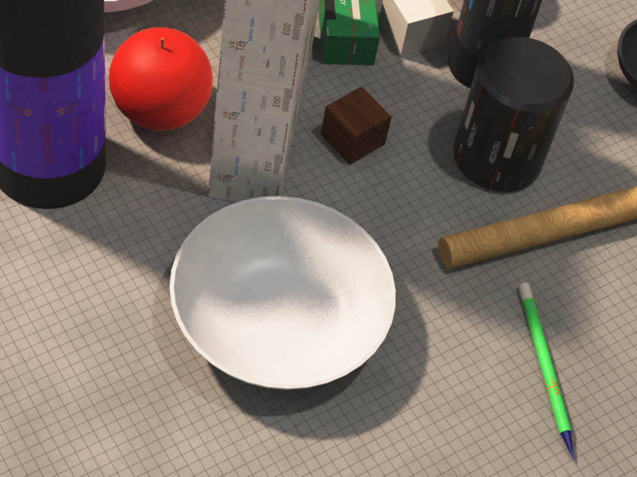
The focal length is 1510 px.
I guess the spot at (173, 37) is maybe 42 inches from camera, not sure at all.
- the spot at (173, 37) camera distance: 46 inches.
